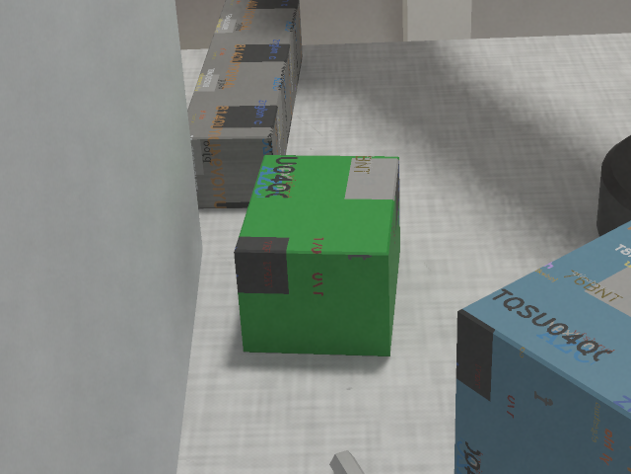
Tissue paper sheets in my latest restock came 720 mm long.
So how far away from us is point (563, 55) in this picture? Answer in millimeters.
approximately 730 mm

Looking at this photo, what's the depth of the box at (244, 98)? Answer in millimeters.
approximately 606 mm

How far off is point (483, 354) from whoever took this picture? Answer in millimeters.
approximately 292 mm

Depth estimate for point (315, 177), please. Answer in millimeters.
approximately 510 mm

